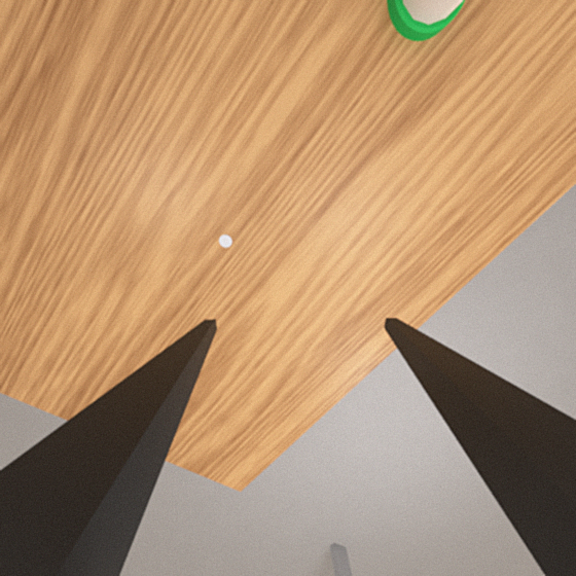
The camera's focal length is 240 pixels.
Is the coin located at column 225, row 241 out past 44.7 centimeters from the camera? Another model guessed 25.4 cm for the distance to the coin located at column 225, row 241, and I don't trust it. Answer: No.
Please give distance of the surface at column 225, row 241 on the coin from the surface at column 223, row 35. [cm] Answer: 24.5
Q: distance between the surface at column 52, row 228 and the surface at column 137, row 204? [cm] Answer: 12.9
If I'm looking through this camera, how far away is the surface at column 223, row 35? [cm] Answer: 29.1
